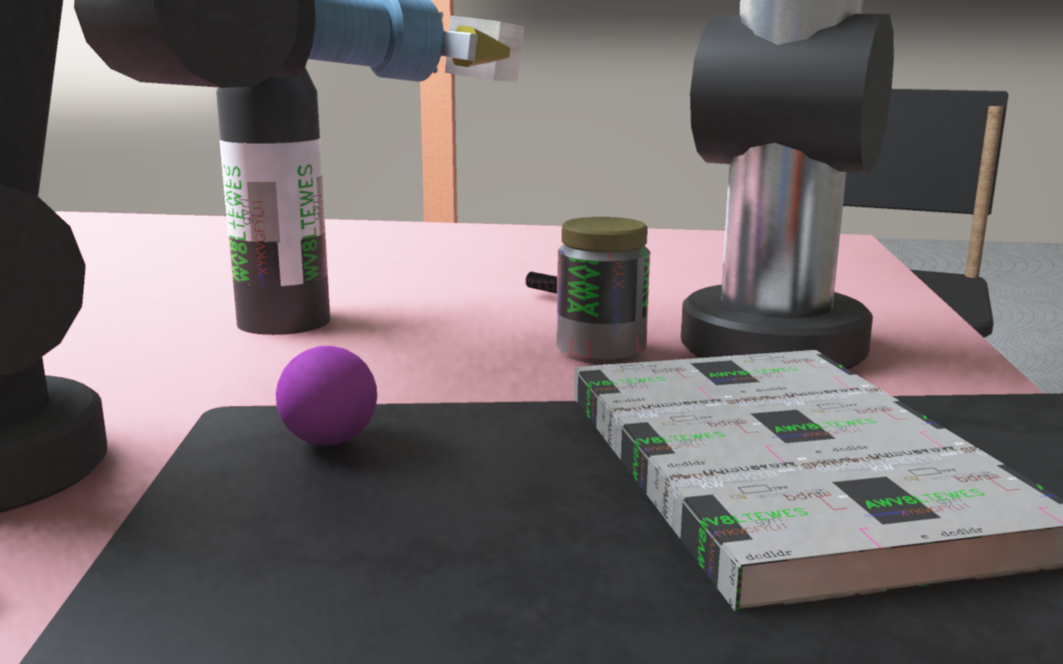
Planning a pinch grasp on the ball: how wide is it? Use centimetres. About 5.4 cm across.
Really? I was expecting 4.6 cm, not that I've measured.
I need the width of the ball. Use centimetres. I'd estimate 5.4 cm.
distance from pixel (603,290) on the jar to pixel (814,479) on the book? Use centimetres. They're about 25 cm apart.
